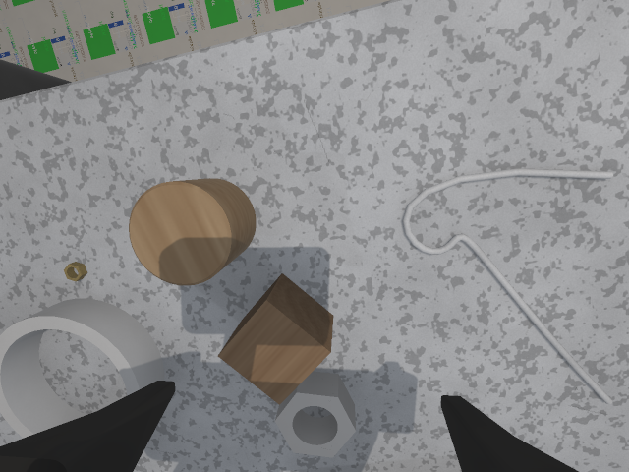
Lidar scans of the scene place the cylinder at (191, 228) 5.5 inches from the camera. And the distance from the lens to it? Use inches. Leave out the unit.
5.5
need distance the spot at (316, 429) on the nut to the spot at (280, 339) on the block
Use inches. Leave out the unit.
3.2
